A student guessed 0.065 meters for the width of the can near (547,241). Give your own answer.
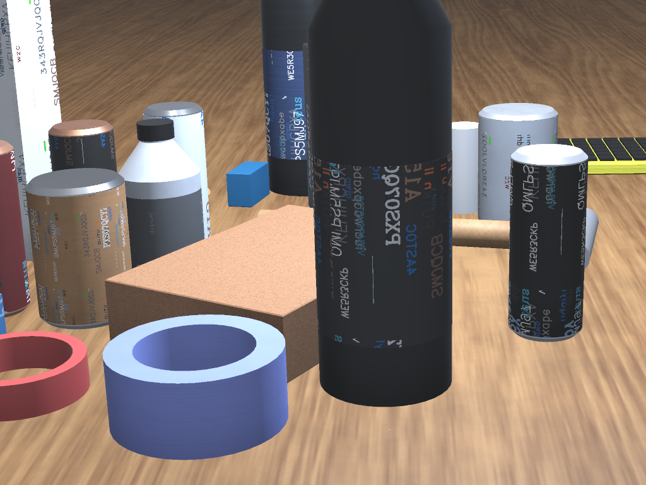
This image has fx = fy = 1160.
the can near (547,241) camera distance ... 0.798 meters
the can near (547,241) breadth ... 0.052 meters
